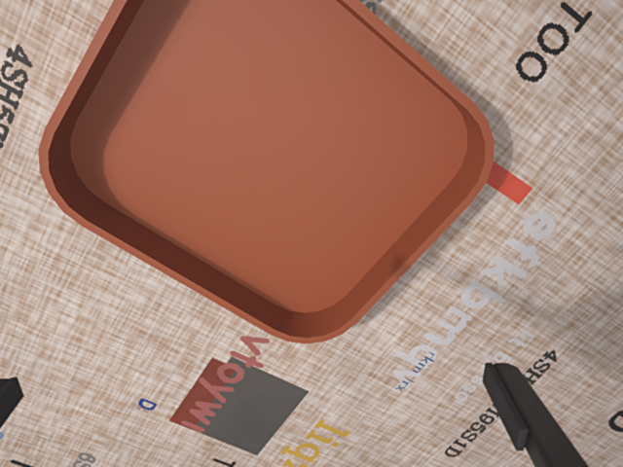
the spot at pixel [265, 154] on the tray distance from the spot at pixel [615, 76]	196 mm.
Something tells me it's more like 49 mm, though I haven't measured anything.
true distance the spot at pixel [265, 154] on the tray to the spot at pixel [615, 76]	196 mm.
